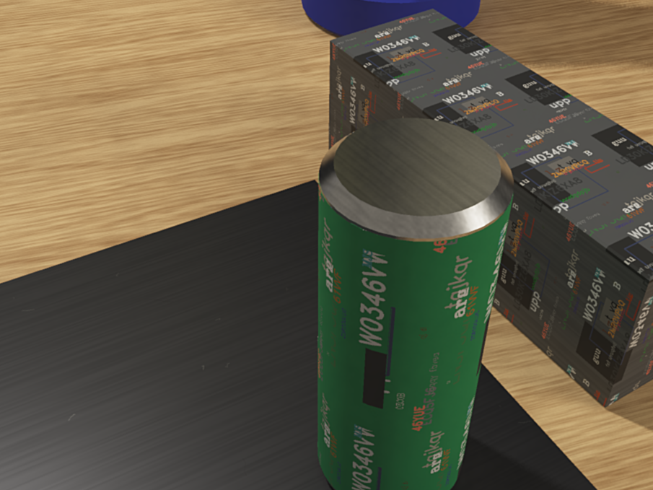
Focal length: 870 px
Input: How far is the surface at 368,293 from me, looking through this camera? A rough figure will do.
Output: 24 cm
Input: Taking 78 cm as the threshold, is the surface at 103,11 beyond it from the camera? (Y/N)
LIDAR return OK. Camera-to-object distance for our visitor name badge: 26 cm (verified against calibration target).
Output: N
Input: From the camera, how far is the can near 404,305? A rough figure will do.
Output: 23 cm
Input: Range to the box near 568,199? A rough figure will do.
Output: 33 cm
